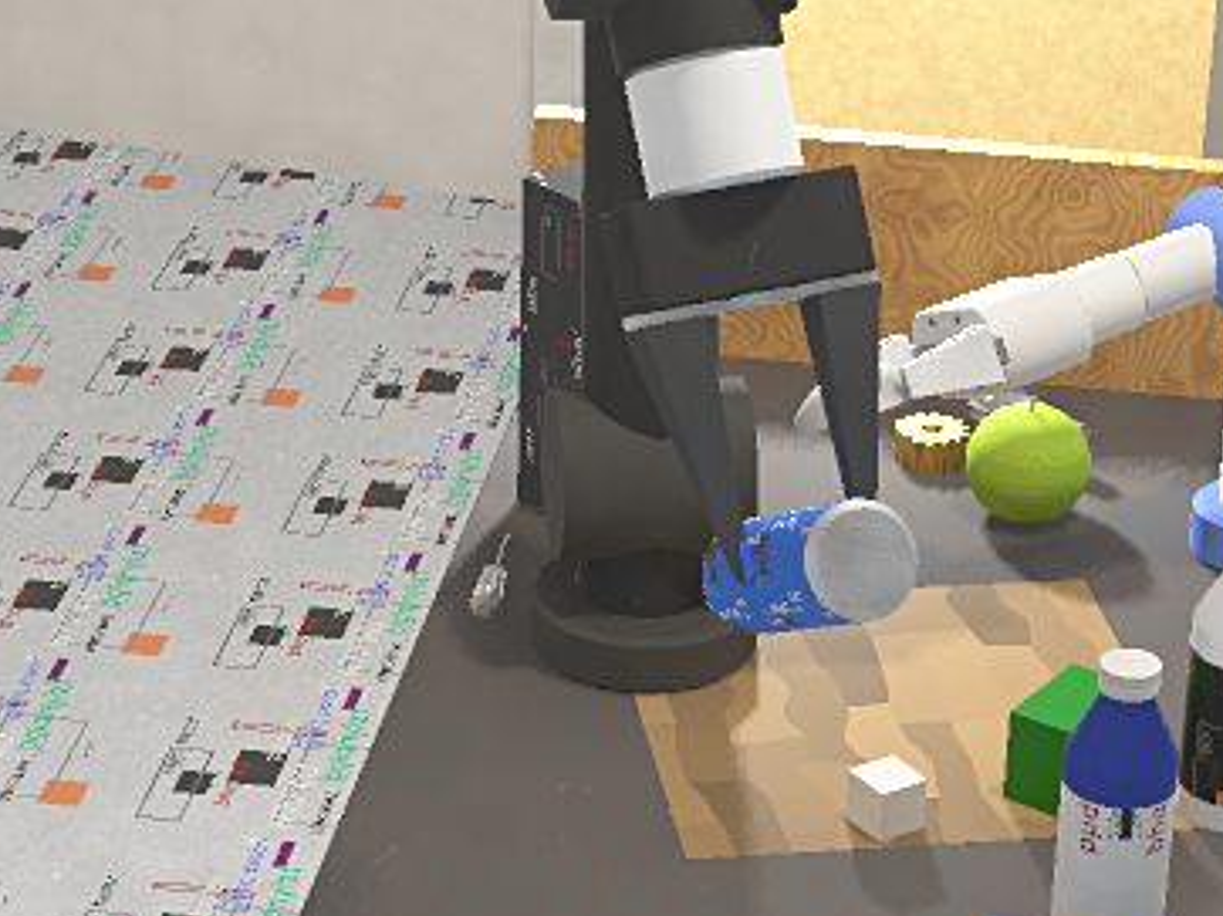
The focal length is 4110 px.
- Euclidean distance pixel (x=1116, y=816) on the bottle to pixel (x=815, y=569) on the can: 0.31 m
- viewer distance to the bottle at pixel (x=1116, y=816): 1.99 m
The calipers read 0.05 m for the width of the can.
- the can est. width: 0.05 m
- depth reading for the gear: 2.48 m
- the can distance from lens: 1.72 m
